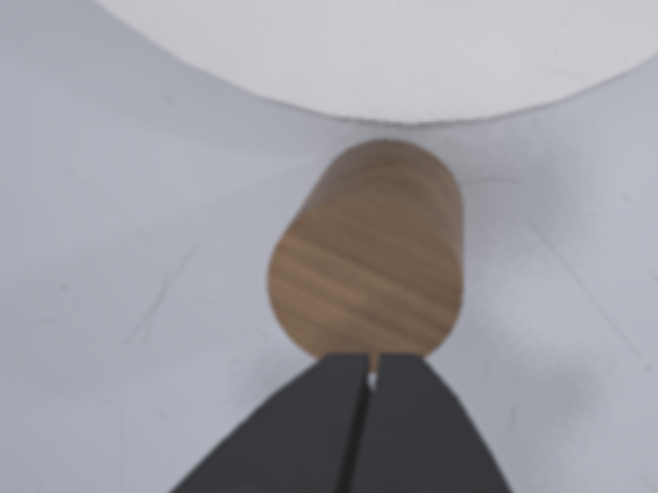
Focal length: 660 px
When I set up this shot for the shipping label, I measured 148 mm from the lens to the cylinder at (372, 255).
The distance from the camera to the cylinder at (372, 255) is 148 mm.
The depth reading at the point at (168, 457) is 251 mm.
